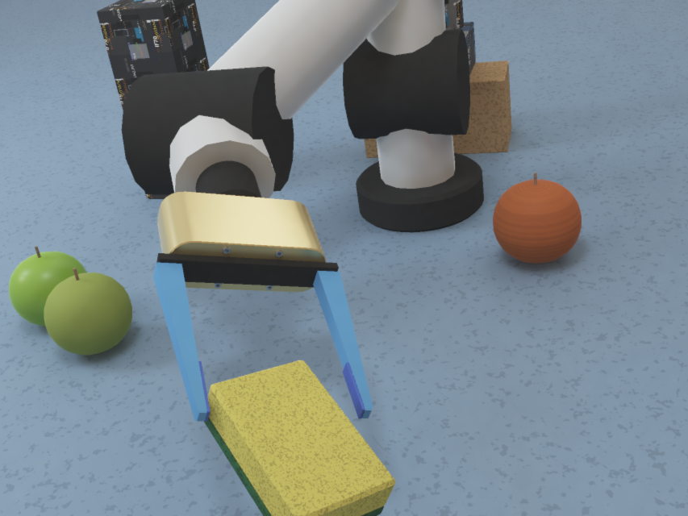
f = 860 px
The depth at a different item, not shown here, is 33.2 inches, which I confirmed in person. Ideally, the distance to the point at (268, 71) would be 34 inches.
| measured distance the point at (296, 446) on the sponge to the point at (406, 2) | 17.9 inches. |
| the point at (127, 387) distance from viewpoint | 25.5 inches. |
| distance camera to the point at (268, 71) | 25.5 inches. |
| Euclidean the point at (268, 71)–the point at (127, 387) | 10.2 inches. |
